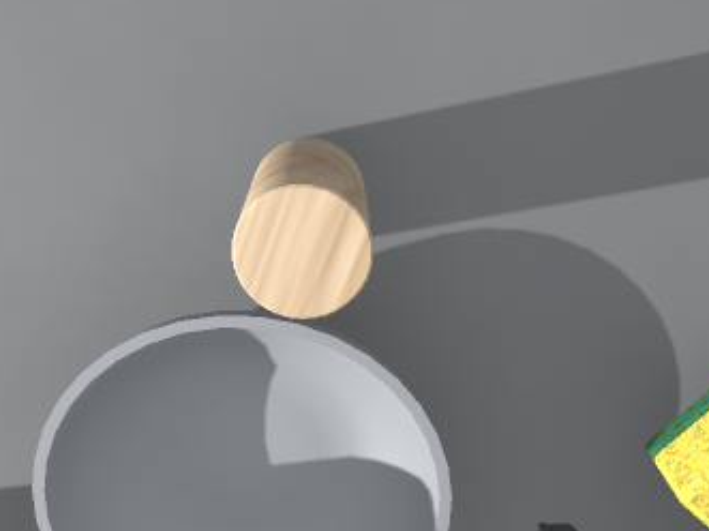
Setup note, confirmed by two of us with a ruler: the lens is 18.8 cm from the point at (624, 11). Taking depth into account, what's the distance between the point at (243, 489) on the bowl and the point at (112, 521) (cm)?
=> 3.4
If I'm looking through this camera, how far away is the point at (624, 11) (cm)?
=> 18.8
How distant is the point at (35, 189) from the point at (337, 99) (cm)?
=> 7.2
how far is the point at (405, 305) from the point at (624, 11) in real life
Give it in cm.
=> 8
